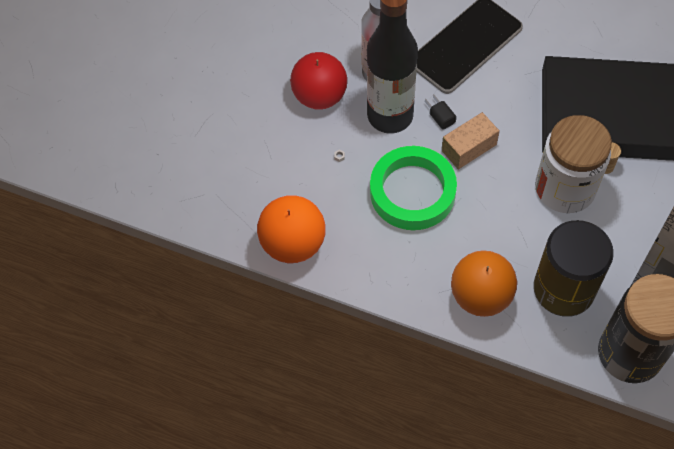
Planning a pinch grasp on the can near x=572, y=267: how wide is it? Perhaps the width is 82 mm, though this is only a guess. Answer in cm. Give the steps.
Distance ≈ 113.6 cm
Edges: (542, 254), (601, 282)
Apparent size = √((601 − 542)² + (282 − 254)²) = 65 px
Focal length ≈ 1040 px
True size = distance × apparent size / focal length = 113.6 × 65 / 1040 = 7.1 cm
